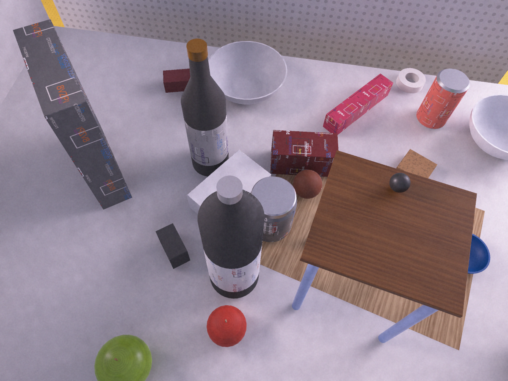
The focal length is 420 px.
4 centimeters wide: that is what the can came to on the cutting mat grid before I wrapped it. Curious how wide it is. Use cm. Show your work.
Real size = 4.0 cm (from the question)
So the width is 4.0 cm.
